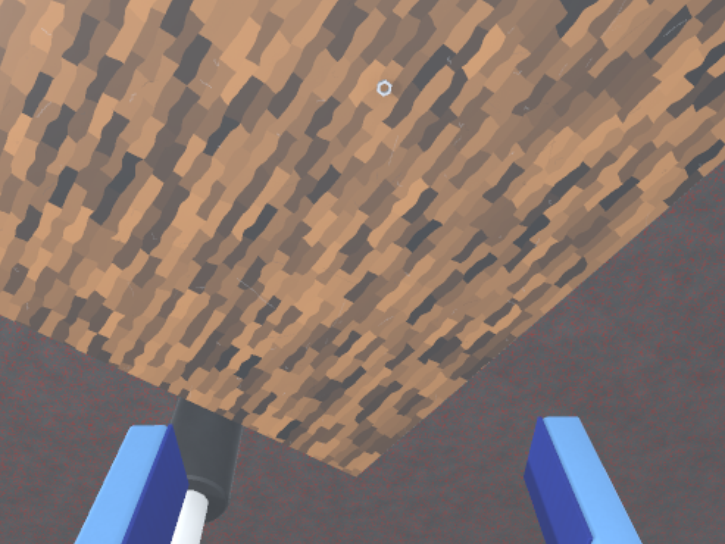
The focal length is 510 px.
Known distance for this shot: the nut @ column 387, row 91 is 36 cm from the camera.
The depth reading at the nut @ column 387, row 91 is 36 cm.
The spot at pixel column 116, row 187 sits 39 cm from the camera.
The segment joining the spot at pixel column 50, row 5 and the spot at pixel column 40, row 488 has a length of 174 cm.
